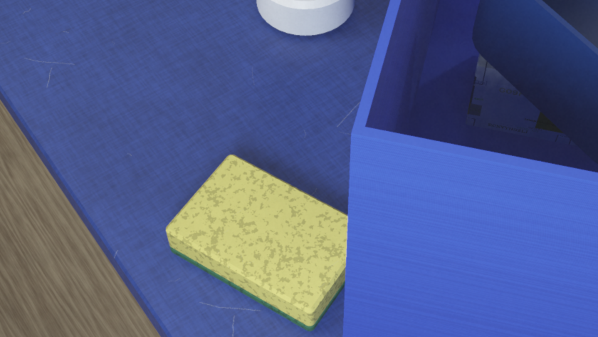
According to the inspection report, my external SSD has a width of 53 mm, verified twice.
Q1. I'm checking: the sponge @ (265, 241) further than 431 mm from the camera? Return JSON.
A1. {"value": true}

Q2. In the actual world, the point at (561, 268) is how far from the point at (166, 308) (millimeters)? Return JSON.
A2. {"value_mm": 258}

